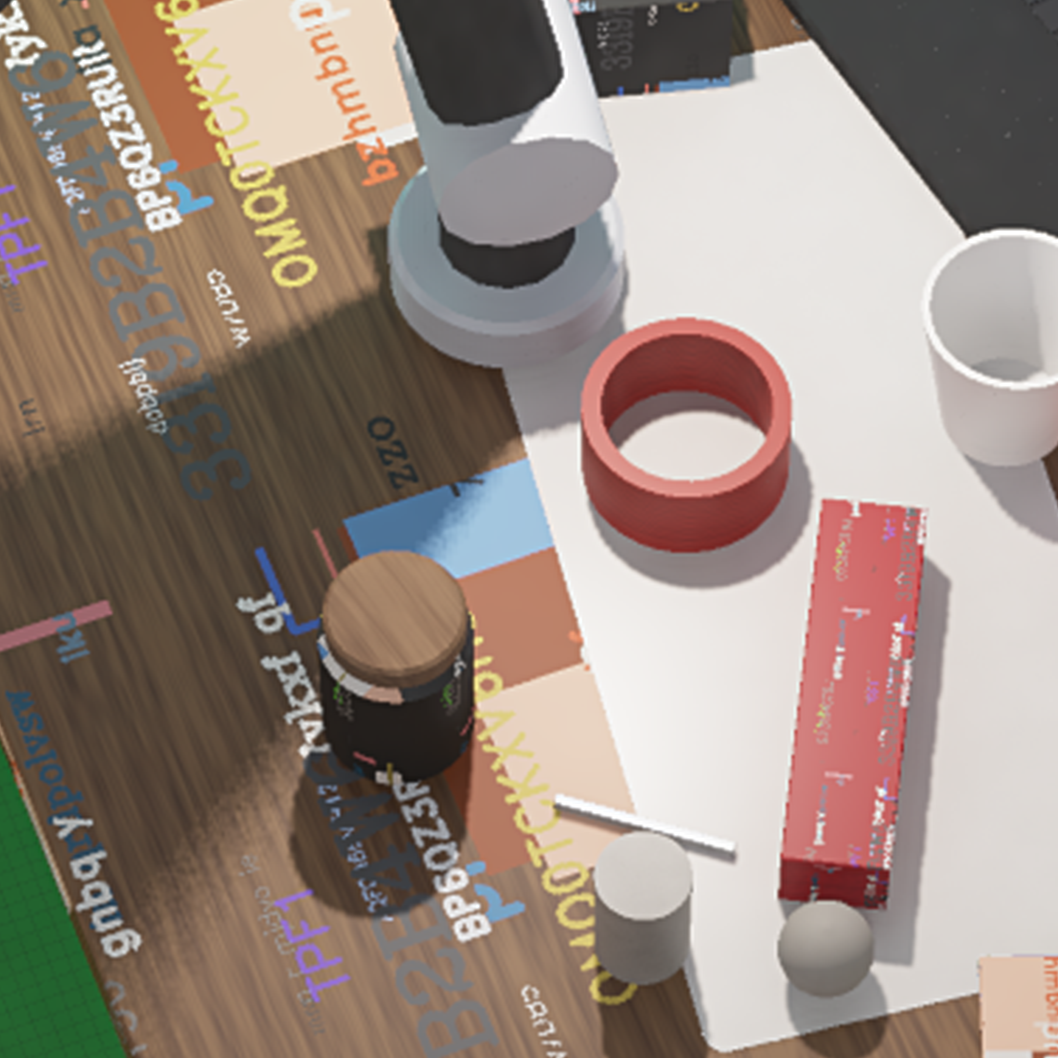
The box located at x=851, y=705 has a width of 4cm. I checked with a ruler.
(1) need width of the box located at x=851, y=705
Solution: 4cm.
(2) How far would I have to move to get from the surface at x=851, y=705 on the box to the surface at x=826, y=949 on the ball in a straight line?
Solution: ~10cm.
